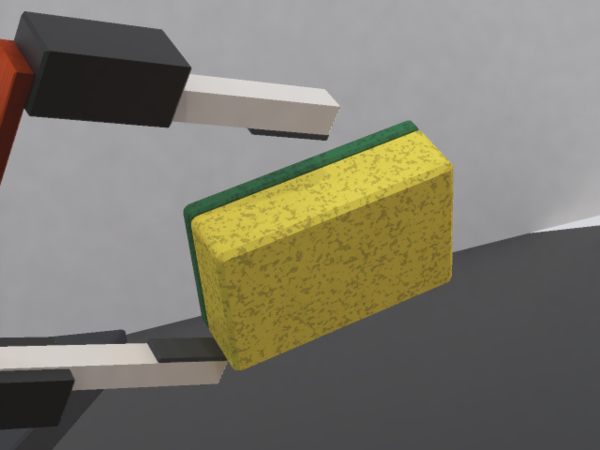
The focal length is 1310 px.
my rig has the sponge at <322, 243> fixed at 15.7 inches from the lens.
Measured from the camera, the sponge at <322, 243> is 15.7 inches away.
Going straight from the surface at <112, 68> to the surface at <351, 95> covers 135.4 inches.
